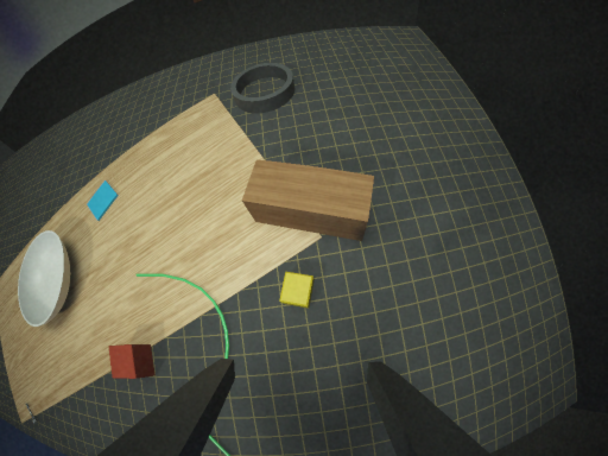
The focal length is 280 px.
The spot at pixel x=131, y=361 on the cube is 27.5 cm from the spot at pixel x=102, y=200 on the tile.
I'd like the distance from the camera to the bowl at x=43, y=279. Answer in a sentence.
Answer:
The bowl at x=43, y=279 is at a depth of 33.2 cm.
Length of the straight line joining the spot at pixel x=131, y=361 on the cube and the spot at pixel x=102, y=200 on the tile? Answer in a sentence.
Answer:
The straight-line distance between the spot at pixel x=131, y=361 on the cube and the spot at pixel x=102, y=200 on the tile is 27.5 cm.
